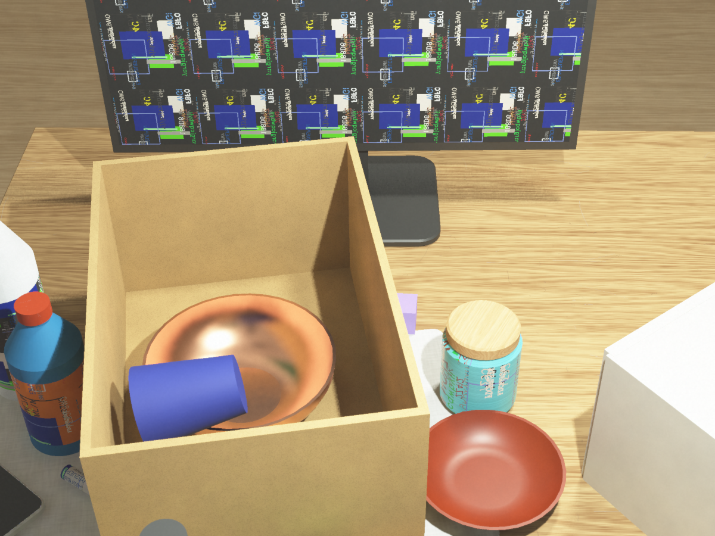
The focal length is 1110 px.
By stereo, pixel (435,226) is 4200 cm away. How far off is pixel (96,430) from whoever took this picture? Its depth is about 84.9 cm.
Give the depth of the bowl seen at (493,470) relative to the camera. About 100.1 cm.
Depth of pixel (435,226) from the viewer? It looks closer to 126.5 cm, so I'd double-check that 4200 cm.
